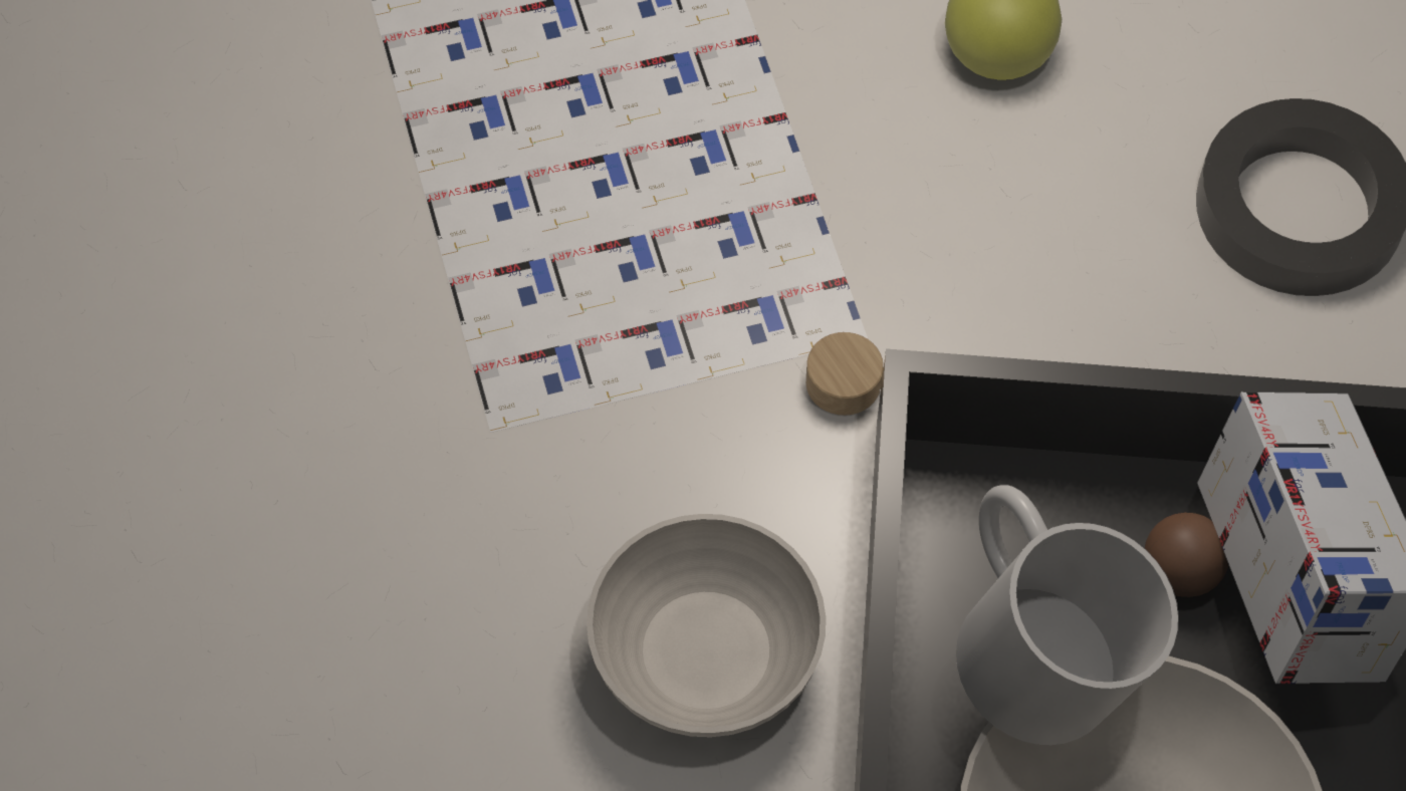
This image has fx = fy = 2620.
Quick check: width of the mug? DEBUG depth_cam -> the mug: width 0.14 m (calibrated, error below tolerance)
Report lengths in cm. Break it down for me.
Physical size ≈ 14.0 cm (as stated)
So the width is 14.0 cm.
